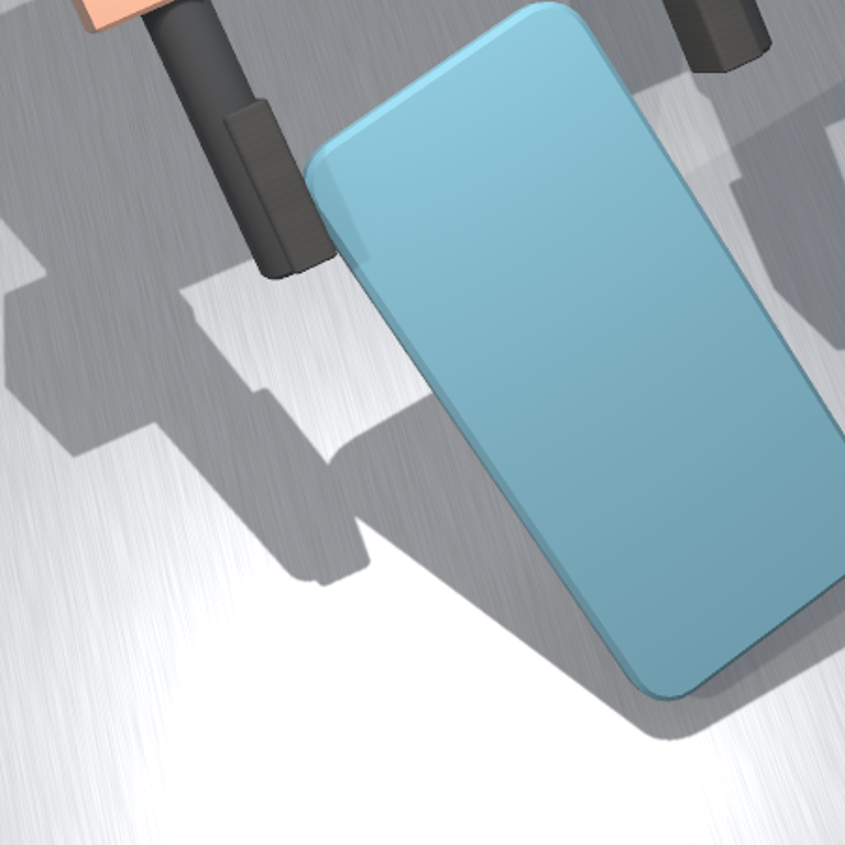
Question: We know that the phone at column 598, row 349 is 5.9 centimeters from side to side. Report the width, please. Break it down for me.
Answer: True span ≈ 5.9 cm (given)
So the width is 5.9 cm.
